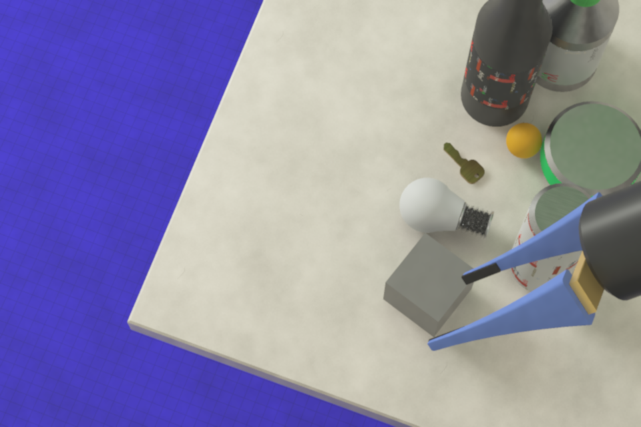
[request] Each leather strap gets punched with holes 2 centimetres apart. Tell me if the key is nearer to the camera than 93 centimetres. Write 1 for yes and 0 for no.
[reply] 0
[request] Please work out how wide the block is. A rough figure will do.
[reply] 6 centimetres
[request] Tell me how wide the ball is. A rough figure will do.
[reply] 3 centimetres
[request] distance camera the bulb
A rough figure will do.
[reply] 121 centimetres
